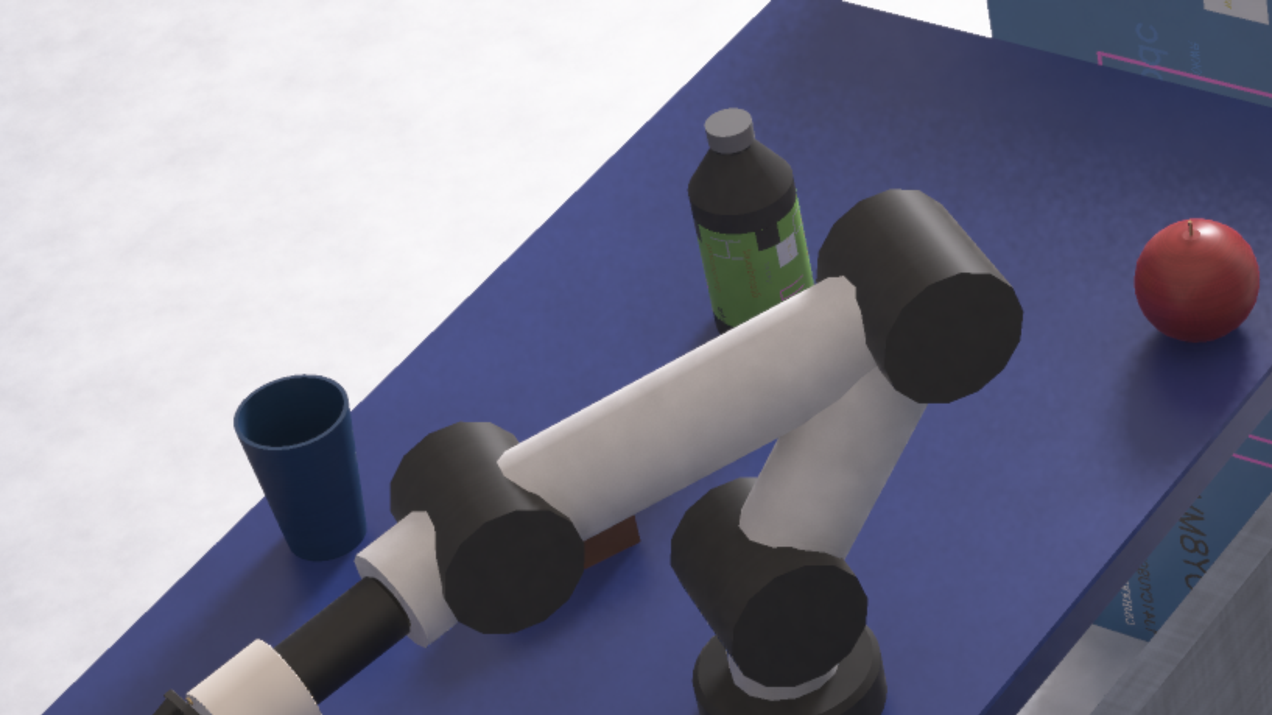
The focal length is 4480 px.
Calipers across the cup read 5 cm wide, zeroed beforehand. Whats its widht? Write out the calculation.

Real size = 5.0 cm, as given
So the width is 5.0 cm.
